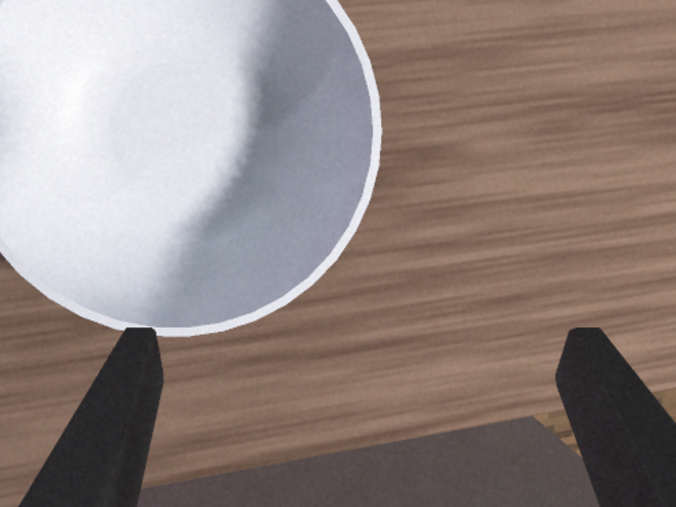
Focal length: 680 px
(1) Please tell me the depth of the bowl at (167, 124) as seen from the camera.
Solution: 24.9cm
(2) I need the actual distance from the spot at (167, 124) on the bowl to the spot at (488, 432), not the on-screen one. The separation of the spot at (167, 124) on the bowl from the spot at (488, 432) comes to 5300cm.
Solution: Roughly 58.1cm. The 5300cm figure must have the wrong number or unit.
